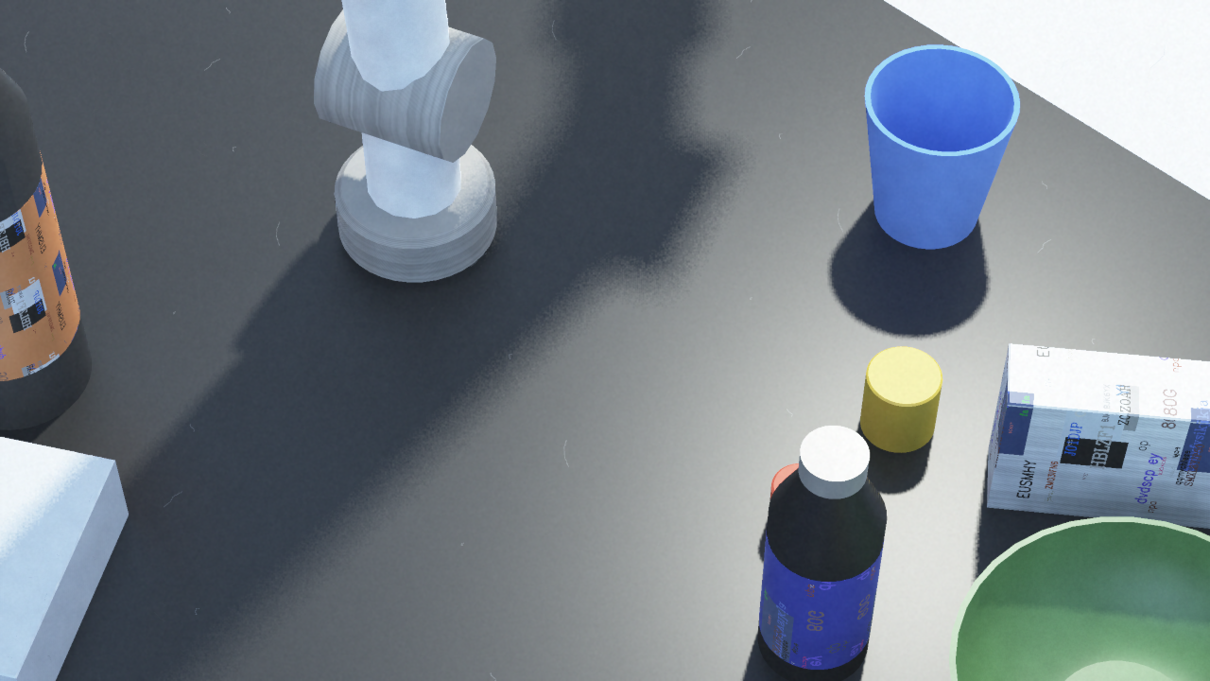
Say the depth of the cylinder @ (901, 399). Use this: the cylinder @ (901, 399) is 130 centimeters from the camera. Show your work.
Distance from the camera = 130.0 cm (as stated)
So the depth is 130.0 cm.
